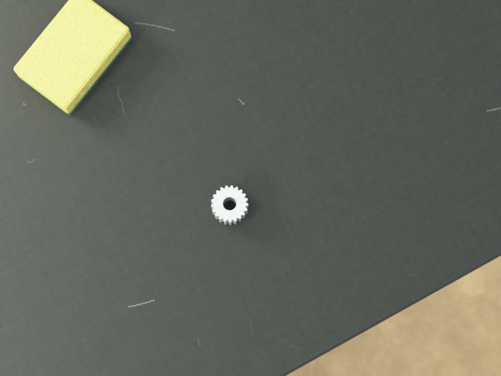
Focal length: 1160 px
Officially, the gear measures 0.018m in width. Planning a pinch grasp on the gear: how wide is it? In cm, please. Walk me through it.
Physical size = 1.8 cm (as stated)
Answer: 1.8 cm
